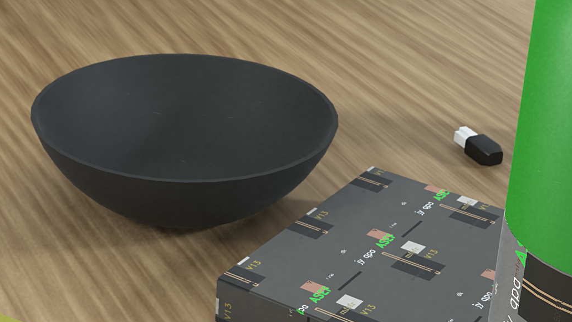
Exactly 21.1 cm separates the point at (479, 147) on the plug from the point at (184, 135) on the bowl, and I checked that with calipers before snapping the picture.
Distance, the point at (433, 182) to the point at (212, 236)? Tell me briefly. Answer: It comes to 17.6 cm.
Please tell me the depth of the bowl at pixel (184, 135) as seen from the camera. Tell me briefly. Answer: Depth: 94.5 cm.
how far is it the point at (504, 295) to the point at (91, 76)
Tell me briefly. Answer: It comes to 47.3 cm.
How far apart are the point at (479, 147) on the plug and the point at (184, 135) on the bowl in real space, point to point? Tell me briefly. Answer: Straight line: 21.1 cm.
